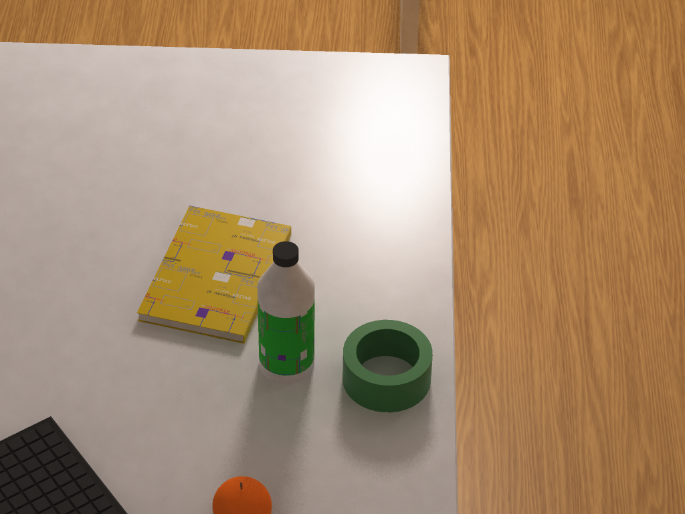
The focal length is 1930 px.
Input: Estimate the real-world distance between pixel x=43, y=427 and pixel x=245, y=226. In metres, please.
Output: I get 0.41 meters.
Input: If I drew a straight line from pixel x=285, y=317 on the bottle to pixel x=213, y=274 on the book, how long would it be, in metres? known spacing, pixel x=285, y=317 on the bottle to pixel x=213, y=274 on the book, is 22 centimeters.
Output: 0.22 meters, as you mentioned.
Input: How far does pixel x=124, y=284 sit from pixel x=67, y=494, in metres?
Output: 0.36 meters
